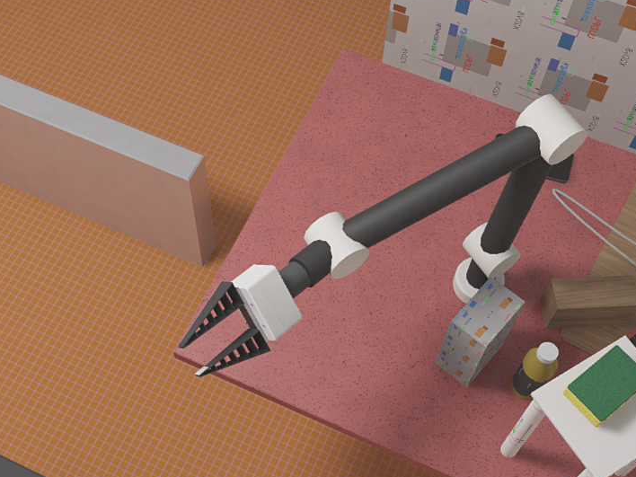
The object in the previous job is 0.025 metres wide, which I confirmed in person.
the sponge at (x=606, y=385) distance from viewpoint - 1.29 metres
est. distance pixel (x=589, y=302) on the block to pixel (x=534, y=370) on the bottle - 0.18 metres
